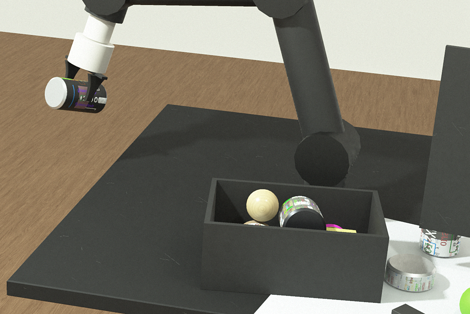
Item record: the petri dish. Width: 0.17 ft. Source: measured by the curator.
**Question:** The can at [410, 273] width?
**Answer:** 0.3 ft.

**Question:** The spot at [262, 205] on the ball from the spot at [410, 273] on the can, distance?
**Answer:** 0.9 ft.

